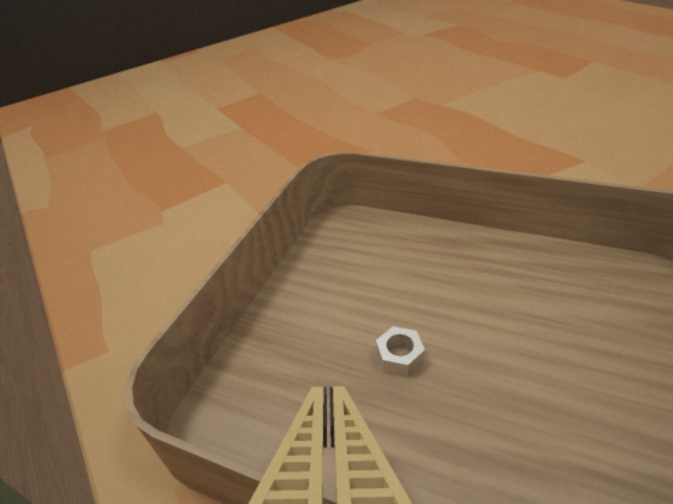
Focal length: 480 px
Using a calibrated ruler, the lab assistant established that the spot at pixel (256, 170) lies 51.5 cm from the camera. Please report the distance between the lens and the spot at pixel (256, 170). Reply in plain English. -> 51.5 cm, as you mentioned.
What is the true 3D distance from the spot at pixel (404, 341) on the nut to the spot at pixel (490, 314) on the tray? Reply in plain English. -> It comes to 6.6 cm.
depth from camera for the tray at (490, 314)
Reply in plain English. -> 33.2 cm.
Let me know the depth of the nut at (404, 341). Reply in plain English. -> The camera is 31.4 cm from the nut at (404, 341).
